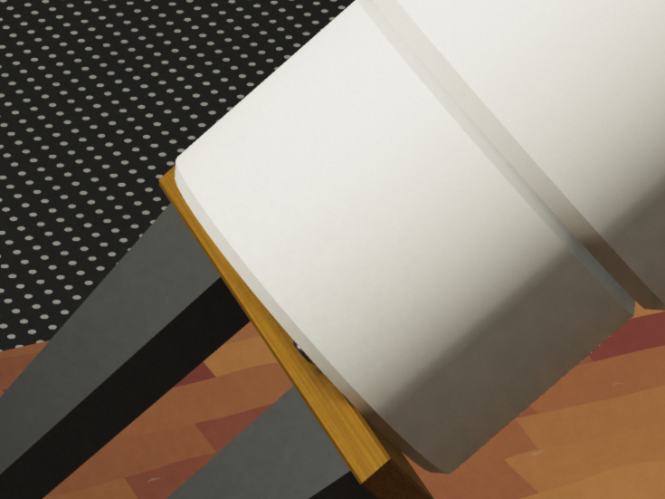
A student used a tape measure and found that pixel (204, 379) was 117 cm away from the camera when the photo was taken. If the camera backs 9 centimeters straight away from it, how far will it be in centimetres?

Going by the figure you gave, it's 126 centimeters.

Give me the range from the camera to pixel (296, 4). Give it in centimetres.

The camera is 279.1 centimeters from pixel (296, 4).

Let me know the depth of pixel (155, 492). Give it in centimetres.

111.7 centimeters from the camera.

